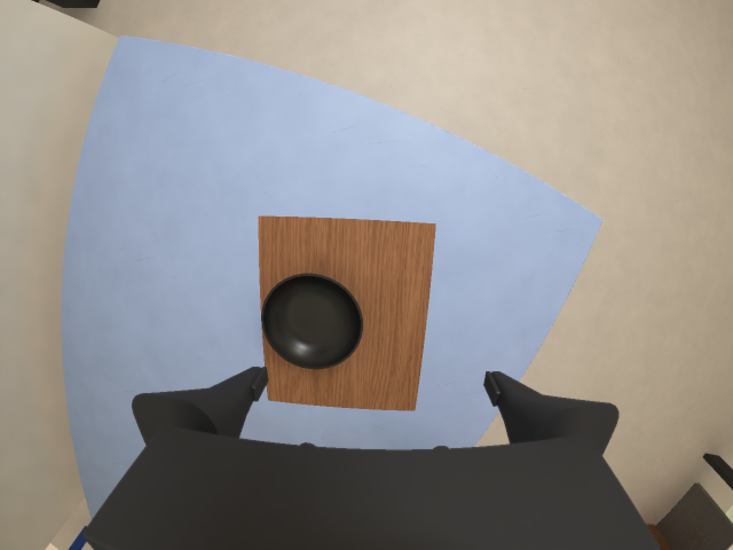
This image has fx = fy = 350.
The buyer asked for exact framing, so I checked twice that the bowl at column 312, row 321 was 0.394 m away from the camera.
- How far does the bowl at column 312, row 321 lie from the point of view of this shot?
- 0.394 m
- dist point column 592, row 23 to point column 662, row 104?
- 0.36 m
